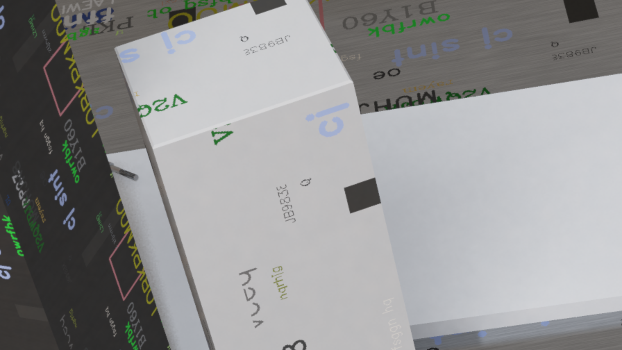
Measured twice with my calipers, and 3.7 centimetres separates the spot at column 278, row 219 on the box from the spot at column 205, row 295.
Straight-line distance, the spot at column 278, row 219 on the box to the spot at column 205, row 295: 3.7 centimetres.
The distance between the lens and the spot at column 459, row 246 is 84.4 centimetres.
